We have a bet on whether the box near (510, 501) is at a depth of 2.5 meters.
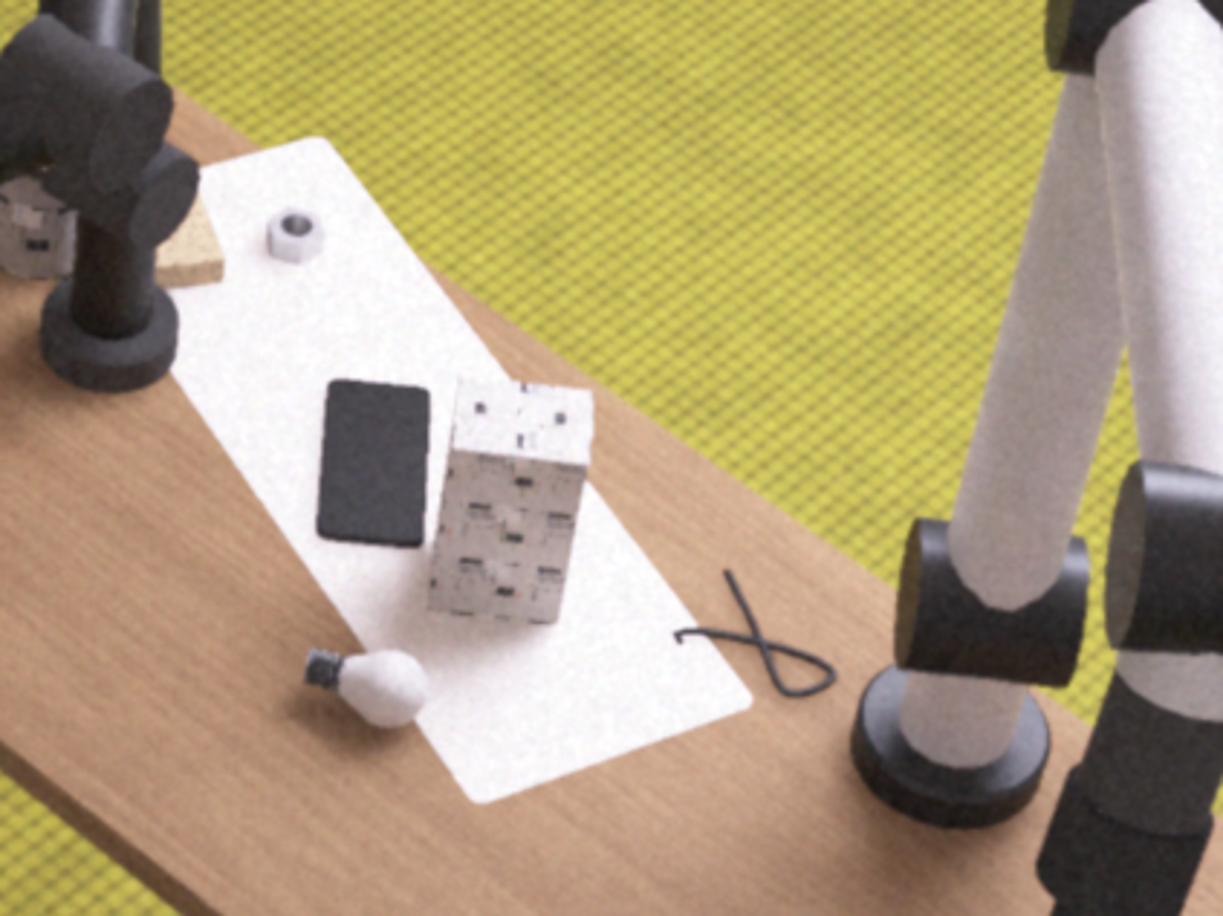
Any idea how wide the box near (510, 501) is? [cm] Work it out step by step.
Depth ≈ 280.8 cm
Opposite edges: (440, 491), (580, 511)
Apparent span = sqrt((580 - 440)^2 + (511 - 491)^2) = 141 px
Focal length ≈ 4310 px
Real span = depth * apparent span / focal length = 280.8 * 141 / 4310 = 9.2 cm
